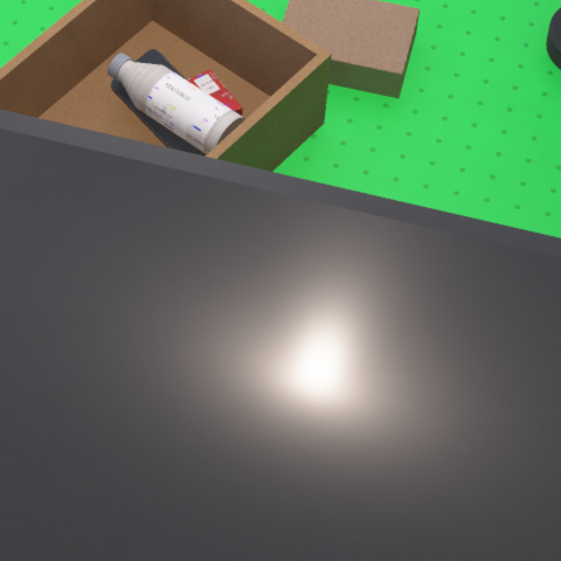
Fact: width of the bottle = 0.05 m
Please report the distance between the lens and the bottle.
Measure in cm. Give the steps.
Actual span ≈ 5.0 cm (as stated)
Edges: (158, 120), (185, 79)
Span in the image = √((185 − 158)² + (120 − 79)²) = 49 px
Focal length ≈ 2550 px
Distance = focal length × actual span / span in the image = 2550 × 5.0 / 49 = 260.2 cm
